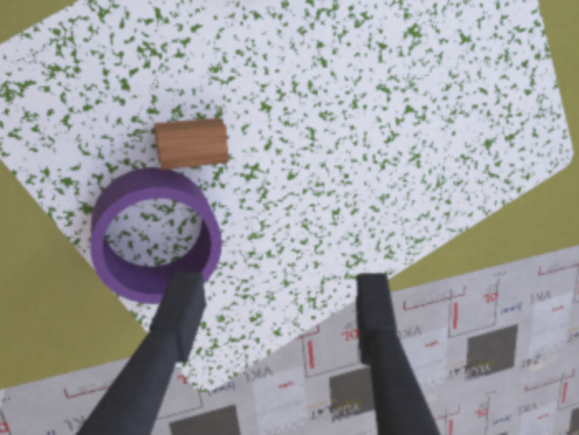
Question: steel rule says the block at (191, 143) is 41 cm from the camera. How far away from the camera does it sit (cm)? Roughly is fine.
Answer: 41 cm

